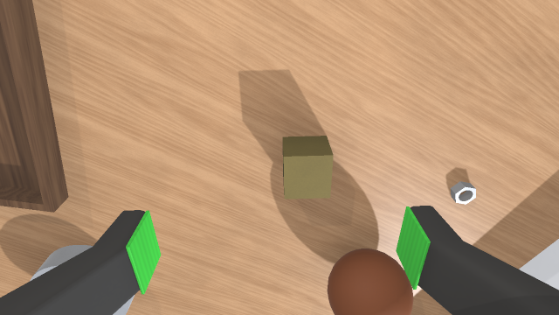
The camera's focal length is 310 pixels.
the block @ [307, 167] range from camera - 6.7 inches
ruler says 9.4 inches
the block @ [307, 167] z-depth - 9.4 inches
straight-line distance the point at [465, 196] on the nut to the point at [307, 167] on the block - 6.5 inches
